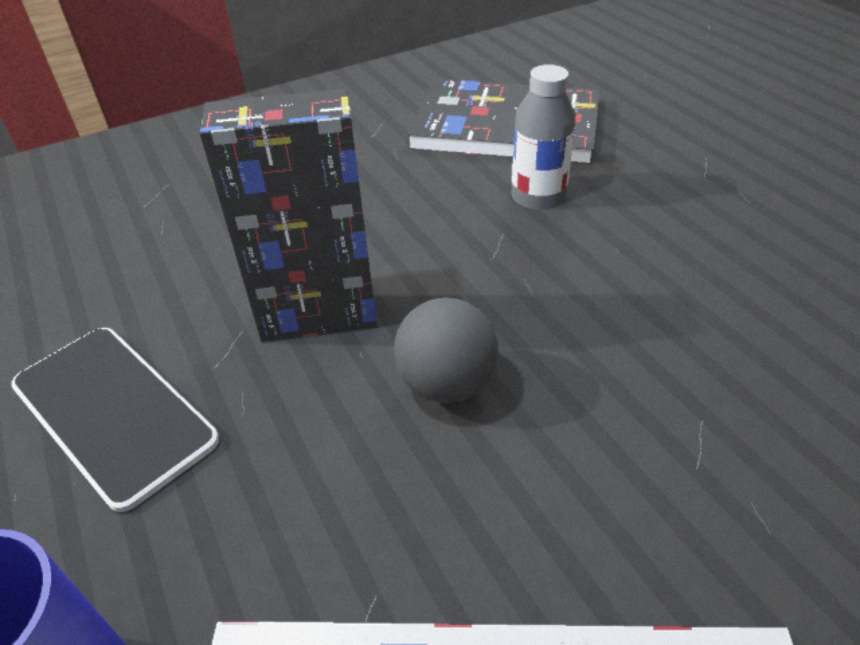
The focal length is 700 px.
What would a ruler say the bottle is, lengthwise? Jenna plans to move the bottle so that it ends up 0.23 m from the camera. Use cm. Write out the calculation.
Distance: about 59.5 cm
Opposite edges: (536, 209), (551, 66)
Size in the image = sqrt((551 - 536)^2 + (209 - 66)^2) = 144 px
True size = distance * size in the image / focal length = 59.5 * 144 / 700 = 12.2 cm
